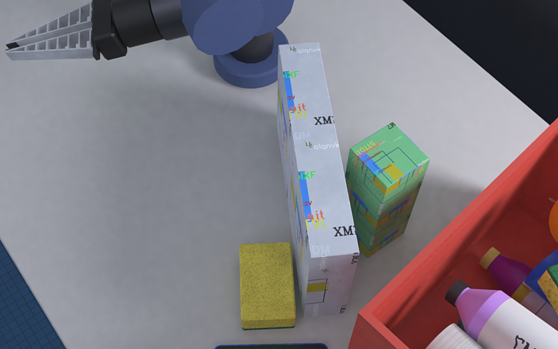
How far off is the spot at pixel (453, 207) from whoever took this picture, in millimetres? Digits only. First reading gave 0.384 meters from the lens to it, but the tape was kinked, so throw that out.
1029

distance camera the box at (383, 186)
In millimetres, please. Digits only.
823

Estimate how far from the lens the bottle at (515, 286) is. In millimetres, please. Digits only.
914

